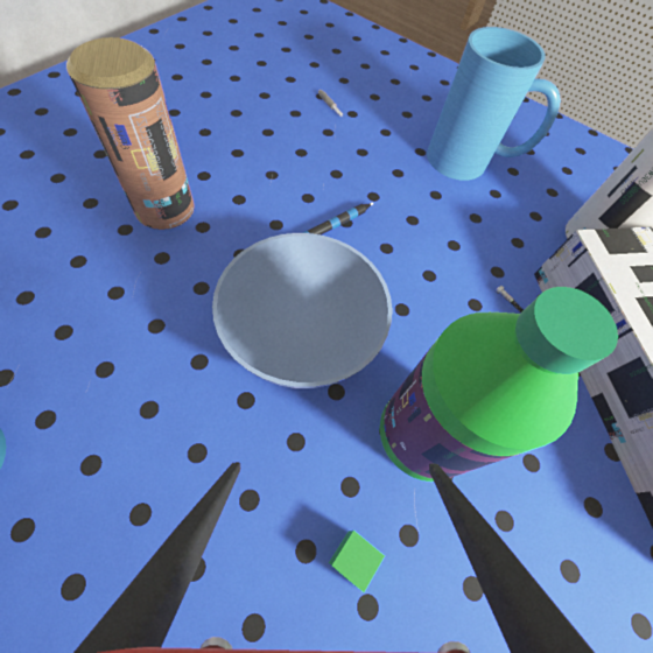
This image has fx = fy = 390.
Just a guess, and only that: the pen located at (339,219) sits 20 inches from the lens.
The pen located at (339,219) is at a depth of 14 inches.
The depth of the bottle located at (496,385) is 6 inches.
